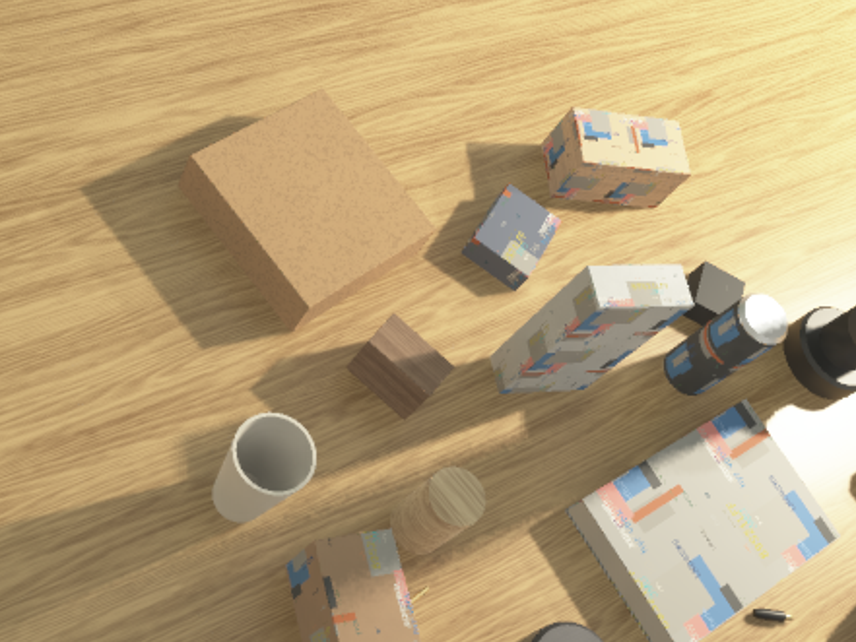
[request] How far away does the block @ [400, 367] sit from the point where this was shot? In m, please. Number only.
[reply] 1.066
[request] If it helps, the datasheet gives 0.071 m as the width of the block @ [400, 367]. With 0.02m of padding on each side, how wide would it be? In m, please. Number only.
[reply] 0.111
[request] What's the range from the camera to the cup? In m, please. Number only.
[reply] 1.021
